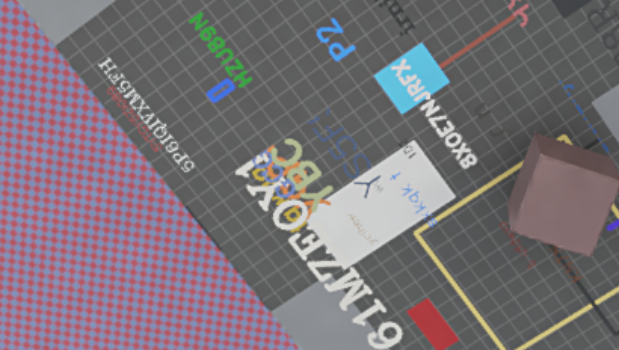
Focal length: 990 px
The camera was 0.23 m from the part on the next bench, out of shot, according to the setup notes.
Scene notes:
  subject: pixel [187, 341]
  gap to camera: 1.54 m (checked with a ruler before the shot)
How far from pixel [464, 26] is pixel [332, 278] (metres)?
0.142 m.
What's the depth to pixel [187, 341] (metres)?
1.54 m.
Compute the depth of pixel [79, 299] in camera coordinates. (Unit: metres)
1.542 m.
